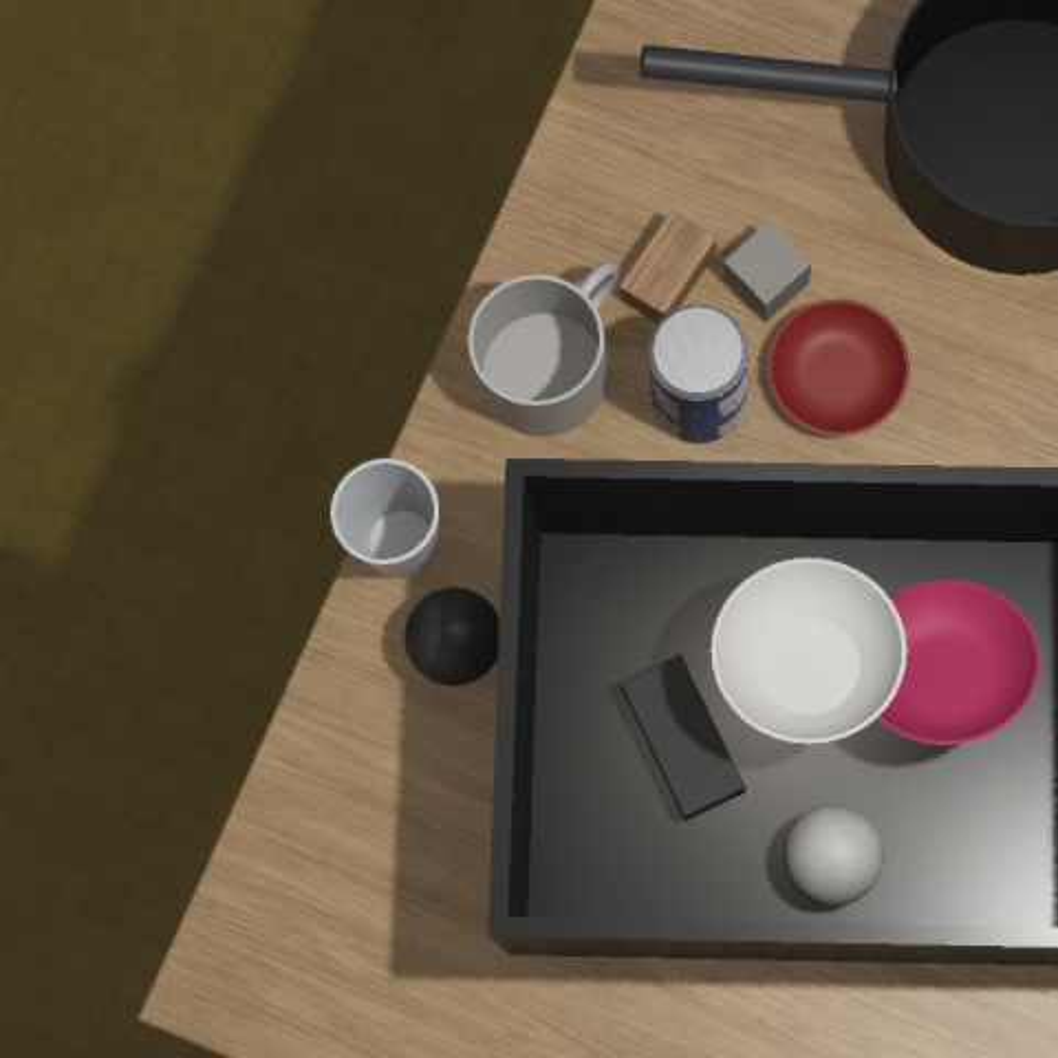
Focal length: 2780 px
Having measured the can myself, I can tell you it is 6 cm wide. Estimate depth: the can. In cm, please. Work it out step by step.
Real span: about 6.0 cm (from the question)
Edges: (651, 373), (746, 373)
Apparent span = 746 - 651 = 95 px
Distance from the camera = focal length * real span / apparent span = 2780 * 6.0 / 95 = 175.6 cm
